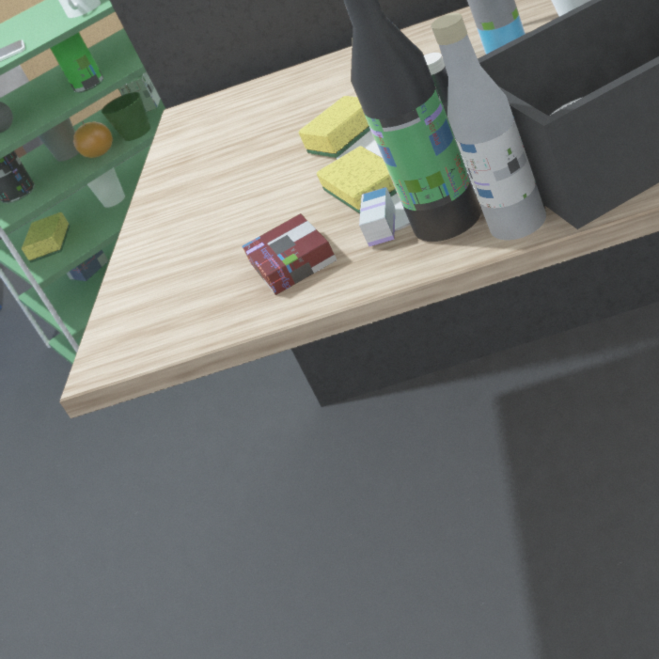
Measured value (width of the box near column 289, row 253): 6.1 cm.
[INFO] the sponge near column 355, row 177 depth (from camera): 99.4 cm.
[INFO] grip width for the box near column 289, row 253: 6.1 cm.
